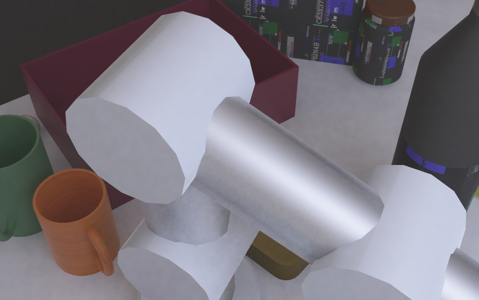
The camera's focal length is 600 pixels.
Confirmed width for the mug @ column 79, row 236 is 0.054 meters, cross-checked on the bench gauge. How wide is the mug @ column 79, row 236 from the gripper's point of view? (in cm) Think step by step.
True span = 5.4 cm (your figure)
No estimate is needed, so the answer is 5.4 cm.
